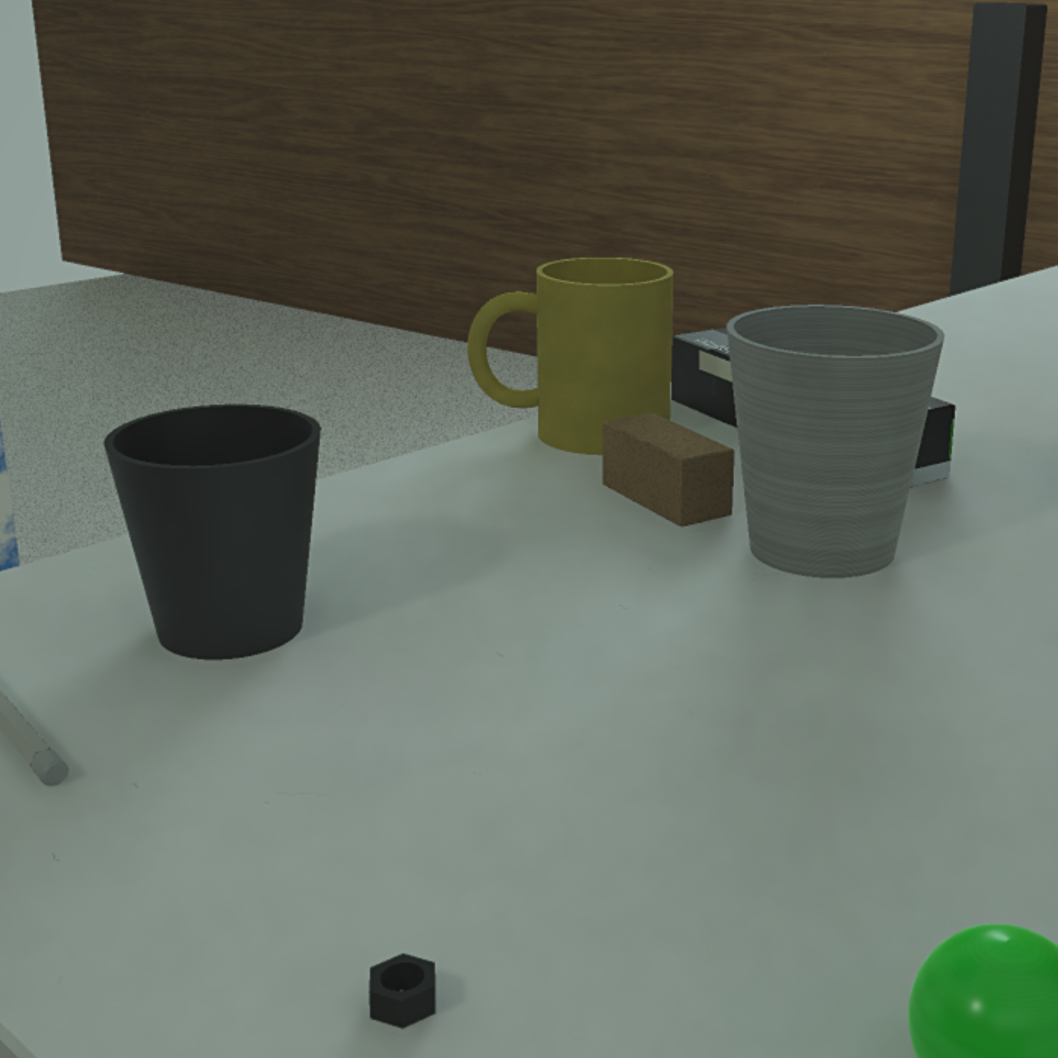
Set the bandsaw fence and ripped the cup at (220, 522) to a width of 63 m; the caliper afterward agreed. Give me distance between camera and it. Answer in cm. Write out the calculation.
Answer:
63 m can't be right, so I'll go by the picture.
Physical size ≈ 6.3 cm
Endpoints: (128, 532), (309, 532)
Size in pixels = 309 − 128 = 181 px
Focal length ≈ 1490 px
Distance = focal length × physical size / size in pixels = 1490 × 6.3 / 181 = 51.9 cm
